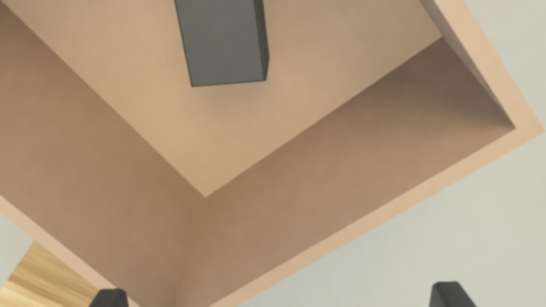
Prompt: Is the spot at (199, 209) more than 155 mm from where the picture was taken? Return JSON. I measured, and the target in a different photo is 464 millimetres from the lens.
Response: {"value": true}

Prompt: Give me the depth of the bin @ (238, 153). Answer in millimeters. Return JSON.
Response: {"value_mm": 190}

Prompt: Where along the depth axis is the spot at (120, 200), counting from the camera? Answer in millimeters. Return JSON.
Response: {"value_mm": 159}

